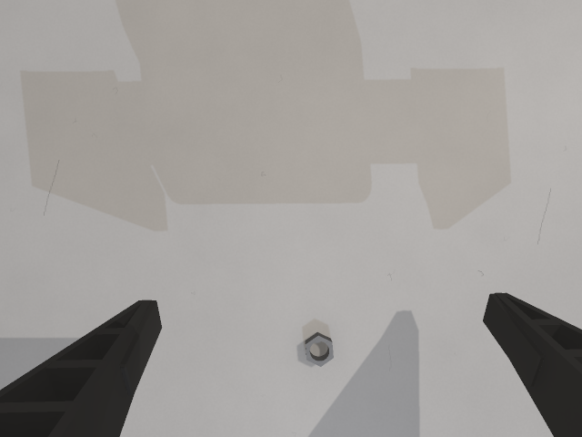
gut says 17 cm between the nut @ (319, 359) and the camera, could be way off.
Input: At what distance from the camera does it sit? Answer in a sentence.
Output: I'd estimate 13.8 cm.
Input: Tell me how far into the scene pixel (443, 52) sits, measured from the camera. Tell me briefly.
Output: Close to 14.4 cm.
